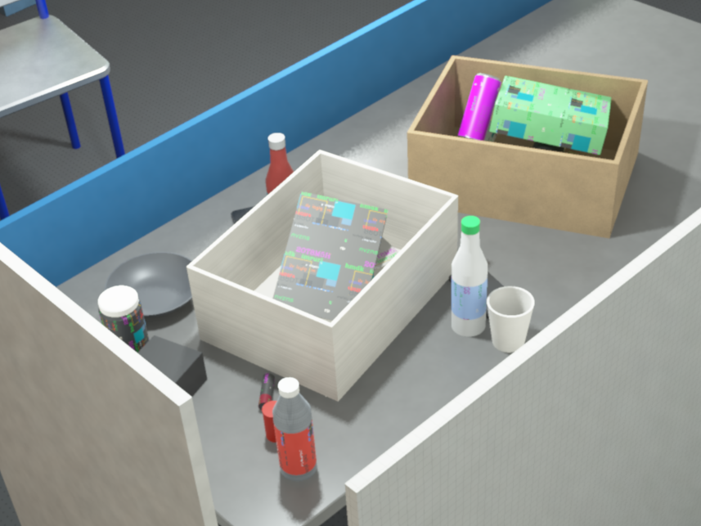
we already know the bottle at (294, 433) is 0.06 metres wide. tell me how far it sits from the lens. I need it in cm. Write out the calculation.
True size ≈ 6.0 cm, as given
Endpoints: (274, 431), (313, 427)
Size in pixels = √((313 - 274)² + (431 - 427)²) = 39 px
Focal length ≈ 1170 px
Distance from the camera = focal length × true size / size in pixels = 1170 × 6.0 / 39 = 180.0 cm
